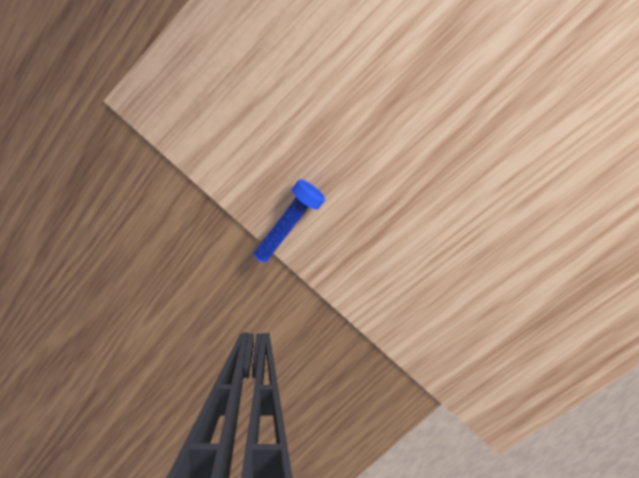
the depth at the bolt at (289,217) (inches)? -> About 10 inches from the camera.
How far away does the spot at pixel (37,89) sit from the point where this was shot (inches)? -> Depth: 9.3 inches.
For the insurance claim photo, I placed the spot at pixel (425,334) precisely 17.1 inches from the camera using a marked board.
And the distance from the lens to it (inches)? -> I'll go with the given 17.1 inches.
